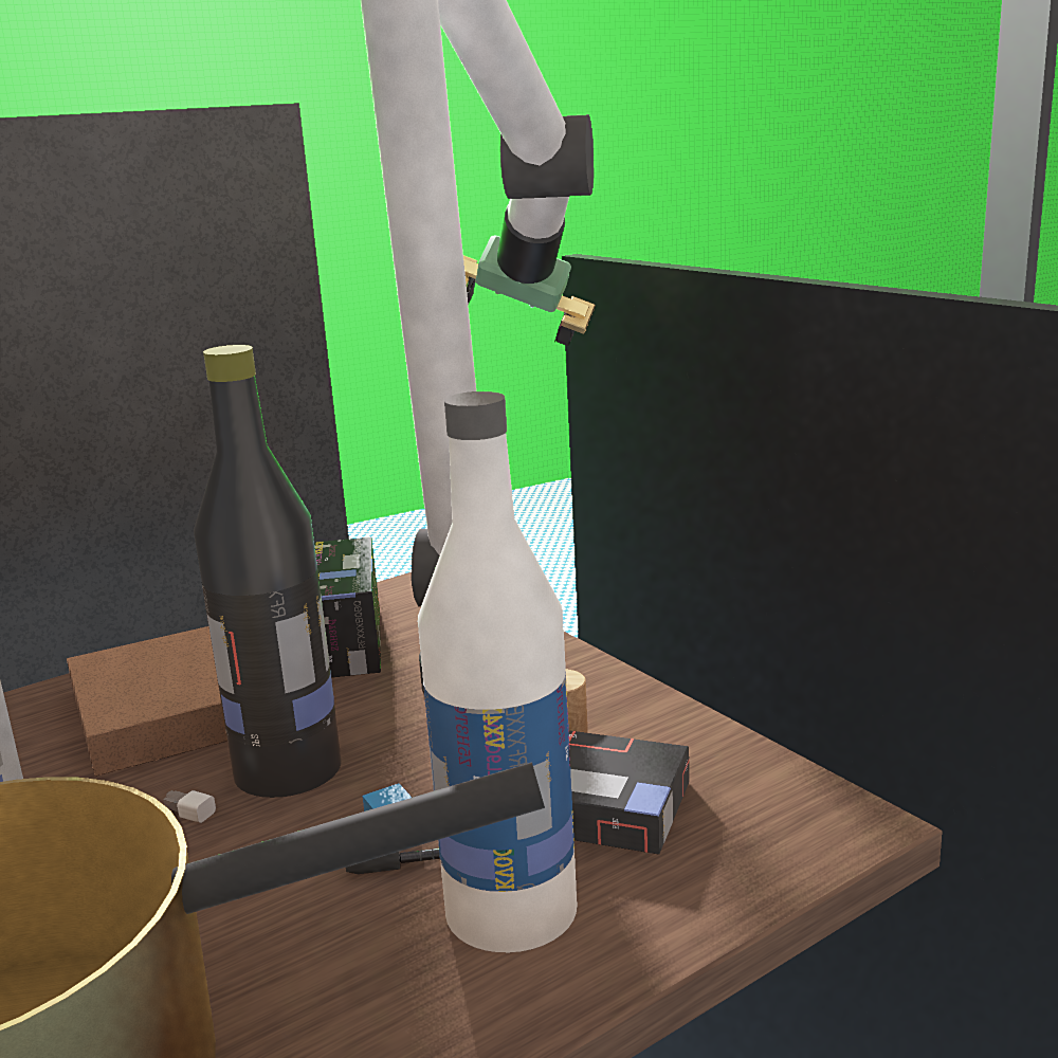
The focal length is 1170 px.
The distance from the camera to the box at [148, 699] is 87.1 centimeters.
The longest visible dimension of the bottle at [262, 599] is 30.5 centimeters.
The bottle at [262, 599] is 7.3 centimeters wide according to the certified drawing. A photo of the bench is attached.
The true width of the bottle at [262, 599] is 7.3 centimeters.
